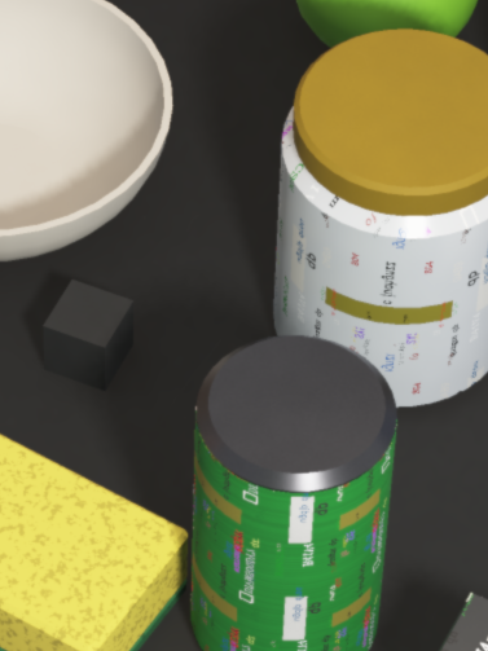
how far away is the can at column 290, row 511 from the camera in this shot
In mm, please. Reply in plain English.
The camera is separated from the can at column 290, row 511 by 1120 mm.
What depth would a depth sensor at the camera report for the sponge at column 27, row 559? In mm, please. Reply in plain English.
The distance between the lens and the sponge at column 27, row 559 is 1196 mm.
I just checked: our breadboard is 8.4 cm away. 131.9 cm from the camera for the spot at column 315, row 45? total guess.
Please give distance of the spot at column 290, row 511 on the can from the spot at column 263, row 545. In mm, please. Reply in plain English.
The 3D distance between the spot at column 290, row 511 on the can and the spot at column 263, row 545 comes to 22 mm.
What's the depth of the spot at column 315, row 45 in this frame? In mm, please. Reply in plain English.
Relative to the camera, the spot at column 315, row 45 sits at a depth of 1411 mm.
